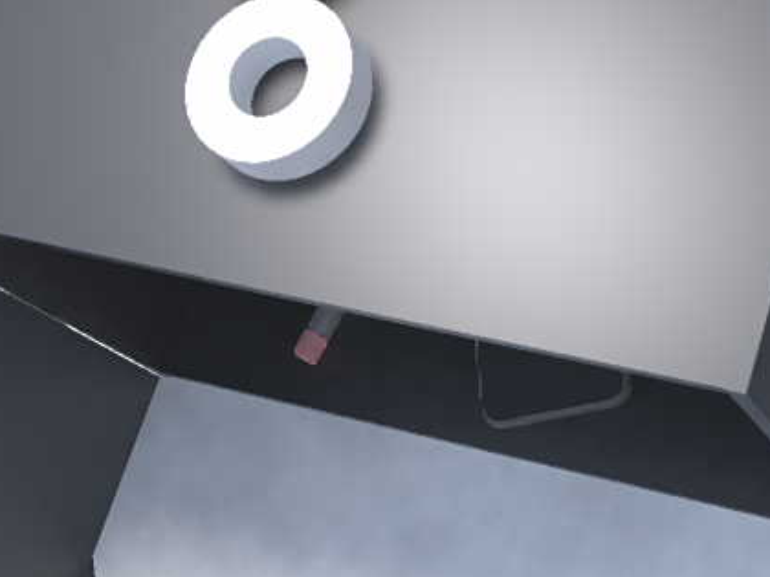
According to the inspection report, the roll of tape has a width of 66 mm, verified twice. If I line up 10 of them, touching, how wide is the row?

It works out to 660 mm.

